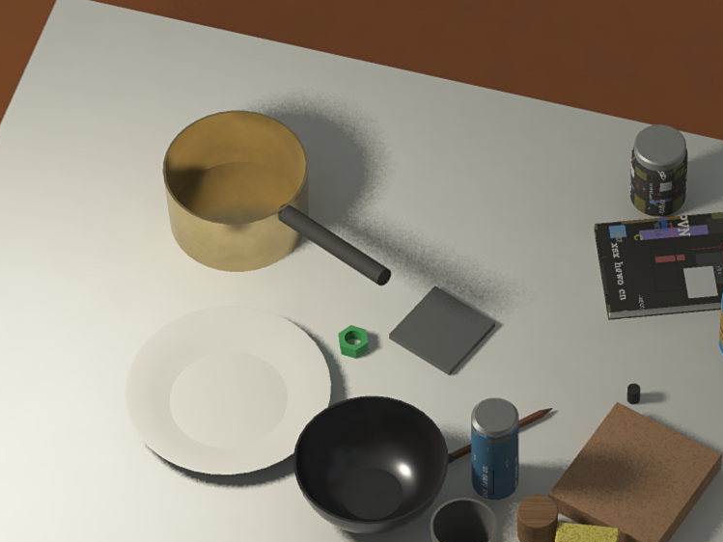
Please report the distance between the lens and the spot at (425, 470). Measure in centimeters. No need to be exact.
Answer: 495 centimeters
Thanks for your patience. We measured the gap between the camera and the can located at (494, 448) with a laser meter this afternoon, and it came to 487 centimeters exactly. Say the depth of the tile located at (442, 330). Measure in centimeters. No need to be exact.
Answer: 509 centimeters
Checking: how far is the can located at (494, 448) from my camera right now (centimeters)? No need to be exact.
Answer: 487 centimeters
